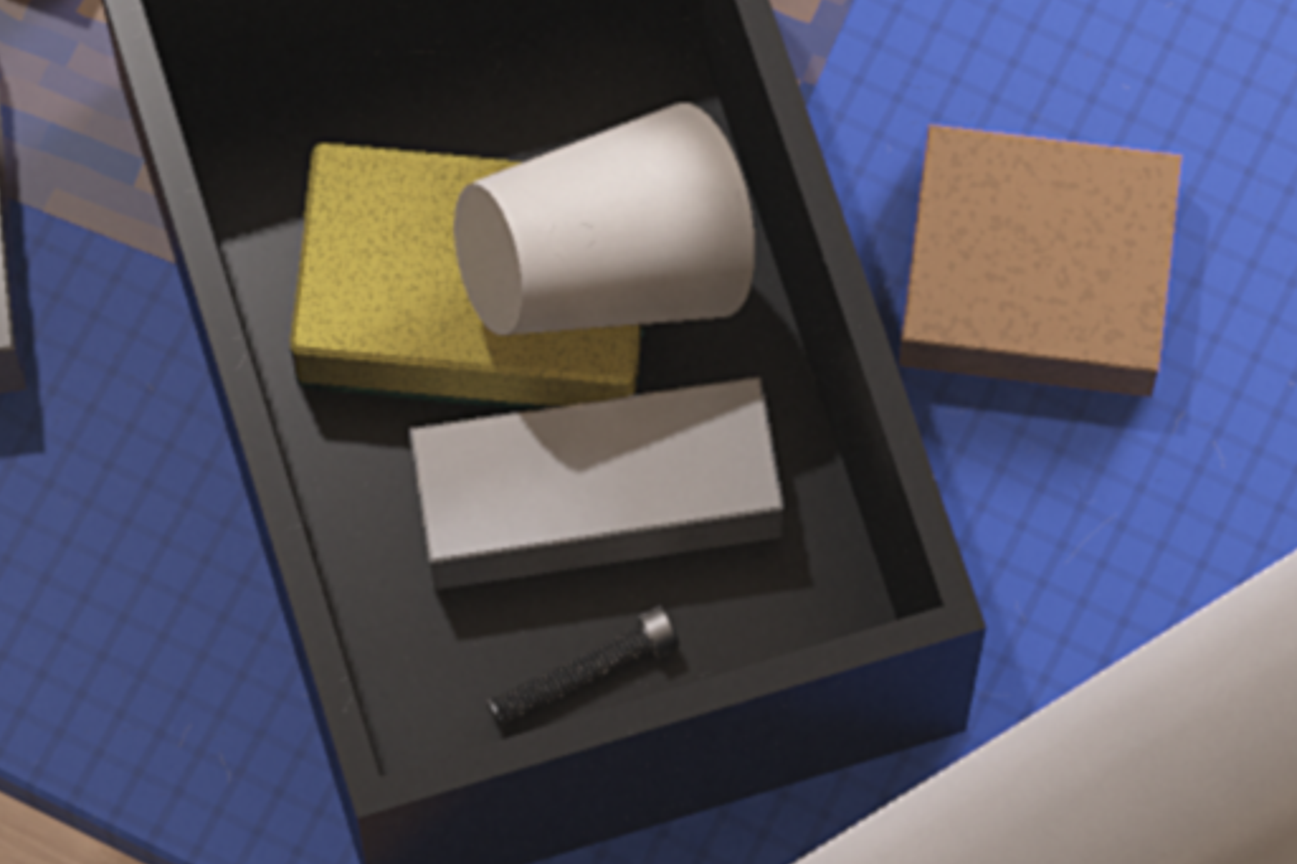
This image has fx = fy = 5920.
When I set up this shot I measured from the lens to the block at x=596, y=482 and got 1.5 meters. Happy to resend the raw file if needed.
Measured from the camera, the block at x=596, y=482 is 1.5 meters away.
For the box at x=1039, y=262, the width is 0.07 meters.
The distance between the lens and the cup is 1.46 meters.
